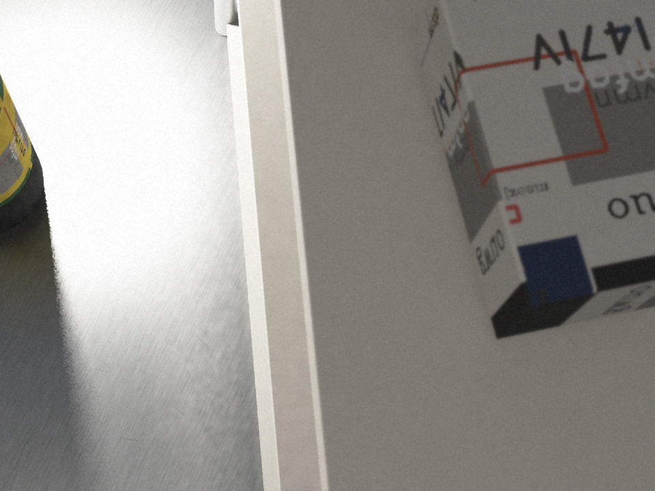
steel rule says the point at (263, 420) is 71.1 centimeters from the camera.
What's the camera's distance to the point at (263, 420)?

71.1 centimeters

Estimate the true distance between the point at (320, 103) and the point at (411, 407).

7.5 centimeters

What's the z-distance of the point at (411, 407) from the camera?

23.8 centimeters

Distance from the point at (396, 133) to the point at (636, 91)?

5.6 centimeters

